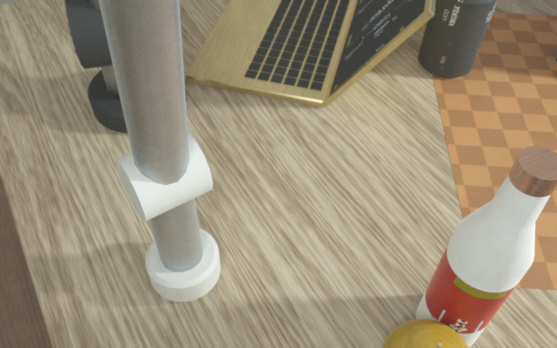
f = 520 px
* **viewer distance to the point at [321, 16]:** 838 mm
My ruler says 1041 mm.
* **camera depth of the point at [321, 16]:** 1041 mm
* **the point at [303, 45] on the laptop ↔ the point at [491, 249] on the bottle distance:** 610 mm
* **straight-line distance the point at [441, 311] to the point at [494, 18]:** 752 mm
